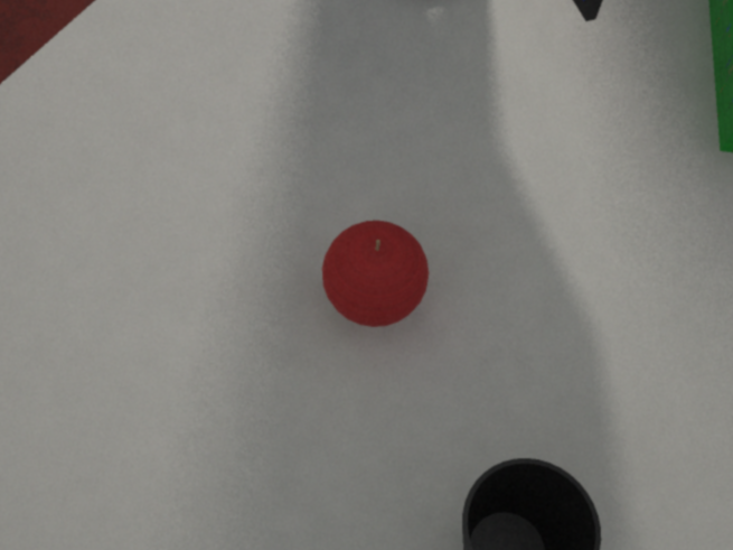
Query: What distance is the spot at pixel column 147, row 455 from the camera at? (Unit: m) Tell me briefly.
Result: The depth is 0.555 m.
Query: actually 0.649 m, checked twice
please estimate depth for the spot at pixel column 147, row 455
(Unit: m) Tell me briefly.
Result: The depth is 0.649 m.
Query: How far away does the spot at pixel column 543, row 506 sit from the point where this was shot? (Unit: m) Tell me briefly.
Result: The depth is 0.603 m.
